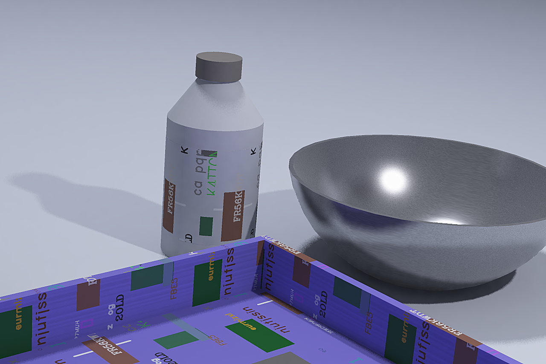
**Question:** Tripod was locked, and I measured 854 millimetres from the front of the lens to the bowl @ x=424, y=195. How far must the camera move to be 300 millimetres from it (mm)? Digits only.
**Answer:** 554

